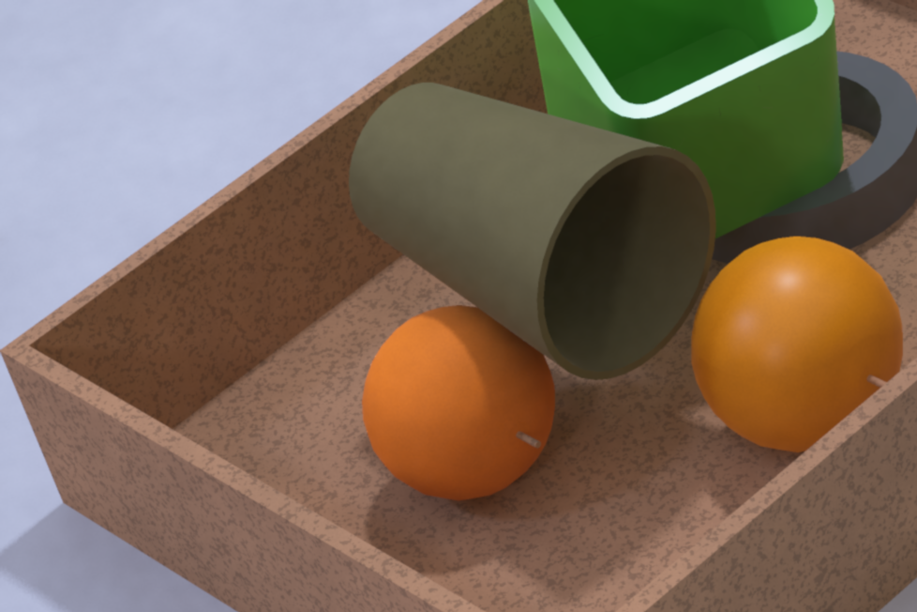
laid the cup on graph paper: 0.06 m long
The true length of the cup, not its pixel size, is 0.06 m.
